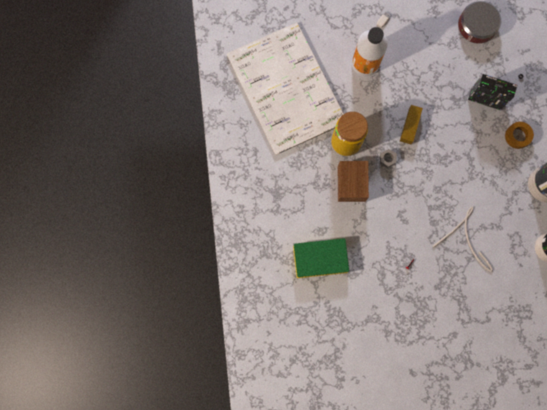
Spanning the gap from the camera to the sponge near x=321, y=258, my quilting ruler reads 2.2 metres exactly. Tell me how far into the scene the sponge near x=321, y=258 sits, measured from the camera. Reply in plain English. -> According to the information above, 2.2 metres.
